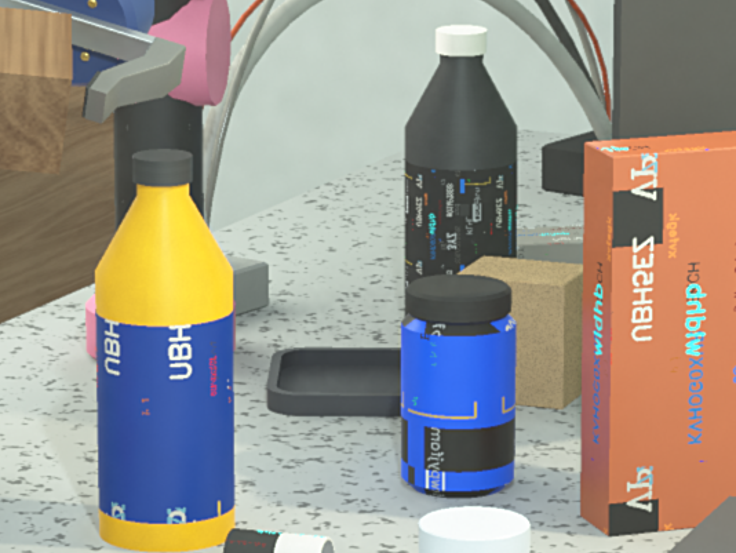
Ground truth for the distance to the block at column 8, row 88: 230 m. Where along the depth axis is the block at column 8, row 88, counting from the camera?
About 2.1 m, going by the photo. Is 230 m a typo?

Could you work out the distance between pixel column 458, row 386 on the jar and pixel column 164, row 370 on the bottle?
0.18 m

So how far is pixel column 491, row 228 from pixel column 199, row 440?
0.41 m

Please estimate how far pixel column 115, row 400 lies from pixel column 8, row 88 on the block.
0.17 m

